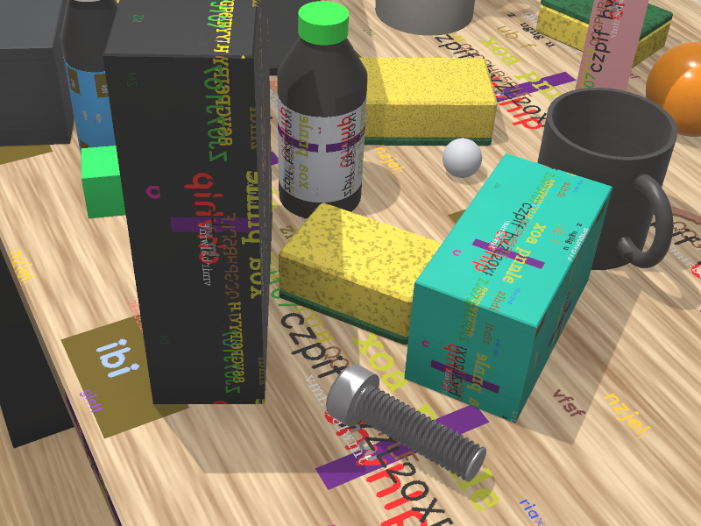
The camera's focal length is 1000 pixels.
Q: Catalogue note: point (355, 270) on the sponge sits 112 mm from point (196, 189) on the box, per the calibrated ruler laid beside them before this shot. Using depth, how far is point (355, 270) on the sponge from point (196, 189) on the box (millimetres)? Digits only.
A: 112
